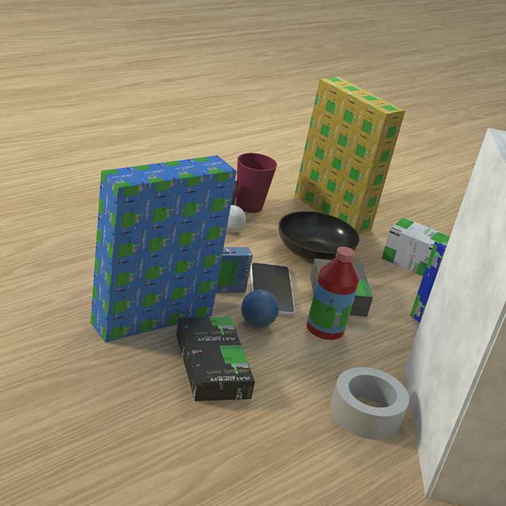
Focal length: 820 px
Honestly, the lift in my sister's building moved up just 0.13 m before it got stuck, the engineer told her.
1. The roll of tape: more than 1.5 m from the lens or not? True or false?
False
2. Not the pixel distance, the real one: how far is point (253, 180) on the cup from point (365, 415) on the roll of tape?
0.68 m
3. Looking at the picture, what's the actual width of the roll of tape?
0.11 m
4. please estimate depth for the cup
1.74 m
